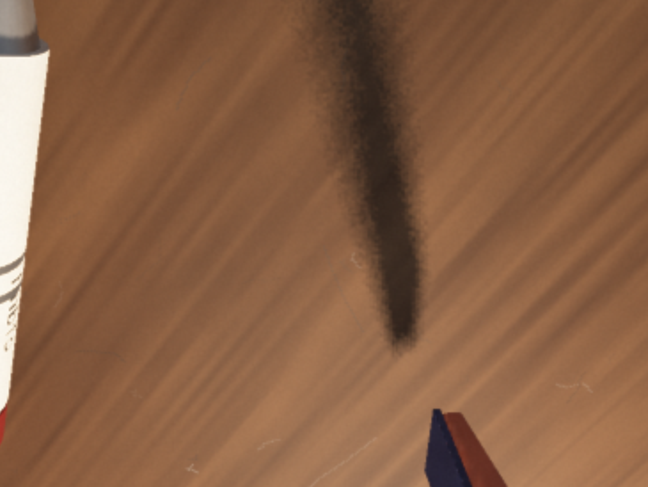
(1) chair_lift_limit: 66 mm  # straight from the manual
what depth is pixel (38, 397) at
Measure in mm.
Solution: Roughly 138 mm from the viewpoint.
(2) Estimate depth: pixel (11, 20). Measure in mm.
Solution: Somewhere near 93 mm.
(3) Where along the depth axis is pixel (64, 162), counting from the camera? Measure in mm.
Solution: About 118 mm.
